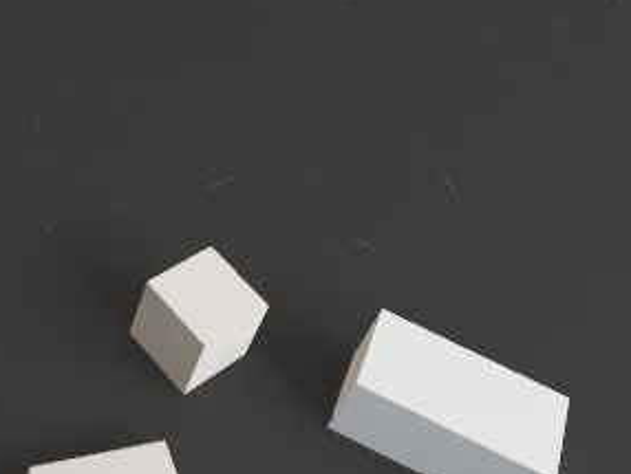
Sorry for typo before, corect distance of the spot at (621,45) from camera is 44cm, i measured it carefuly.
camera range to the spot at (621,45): 44cm
